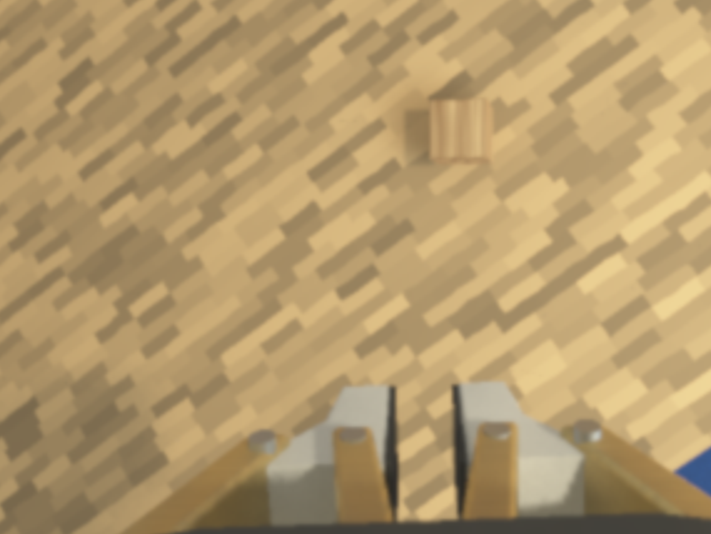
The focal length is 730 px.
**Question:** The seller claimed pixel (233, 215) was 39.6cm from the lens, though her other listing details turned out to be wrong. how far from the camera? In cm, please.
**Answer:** 46.3 cm

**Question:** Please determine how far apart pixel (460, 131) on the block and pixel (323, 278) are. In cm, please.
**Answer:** 12.4 cm

